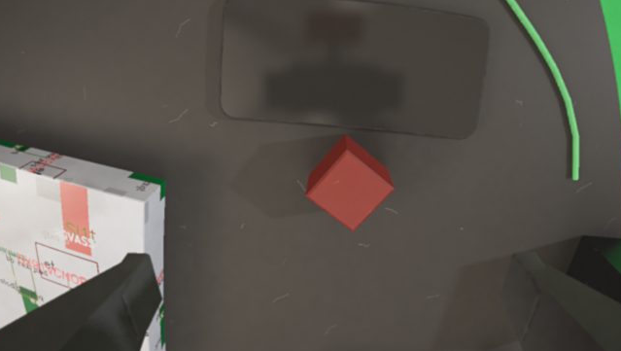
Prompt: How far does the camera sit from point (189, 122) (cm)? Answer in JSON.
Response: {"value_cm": 25.1}

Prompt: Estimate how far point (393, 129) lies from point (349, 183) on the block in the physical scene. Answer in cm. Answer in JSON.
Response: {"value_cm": 4.6}

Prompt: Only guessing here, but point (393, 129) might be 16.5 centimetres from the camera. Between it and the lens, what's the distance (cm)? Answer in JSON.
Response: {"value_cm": 23.7}

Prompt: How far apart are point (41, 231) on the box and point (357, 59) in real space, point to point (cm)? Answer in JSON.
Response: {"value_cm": 24.9}

